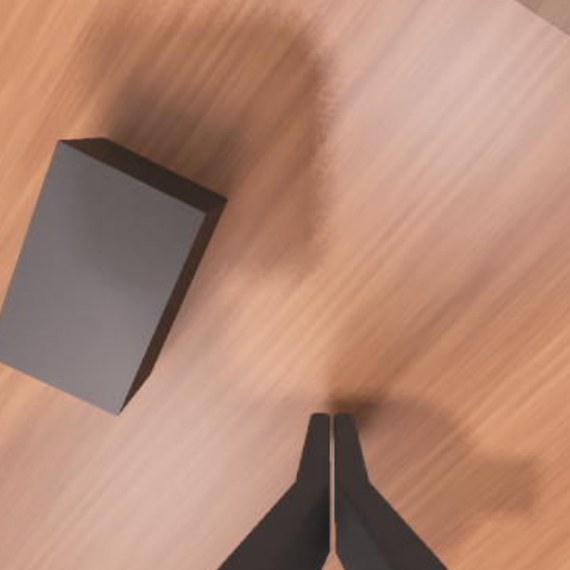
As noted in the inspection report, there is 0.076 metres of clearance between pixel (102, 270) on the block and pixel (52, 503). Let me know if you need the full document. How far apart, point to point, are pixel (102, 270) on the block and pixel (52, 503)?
0.076 metres.
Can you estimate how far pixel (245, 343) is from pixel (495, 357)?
Approx. 0.056 metres.
